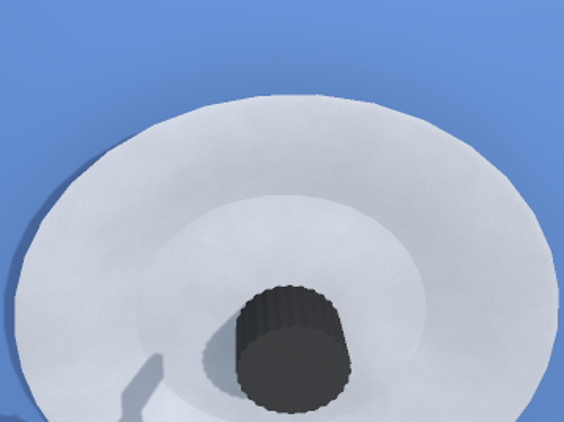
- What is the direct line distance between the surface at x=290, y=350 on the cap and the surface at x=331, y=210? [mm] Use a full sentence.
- As the crow flies, the surface at x=290, y=350 on the cap to the surface at x=331, y=210 is 58 mm.
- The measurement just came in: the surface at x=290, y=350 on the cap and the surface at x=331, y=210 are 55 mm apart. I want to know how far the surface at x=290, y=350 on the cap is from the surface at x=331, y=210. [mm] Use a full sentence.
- The straight-line distance between the surface at x=290, y=350 on the cap and the surface at x=331, y=210 is 55 mm.
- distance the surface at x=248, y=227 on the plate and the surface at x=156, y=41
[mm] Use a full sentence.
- The direct distance between the surface at x=248, y=227 on the plate and the surface at x=156, y=41 works out to 79 mm.
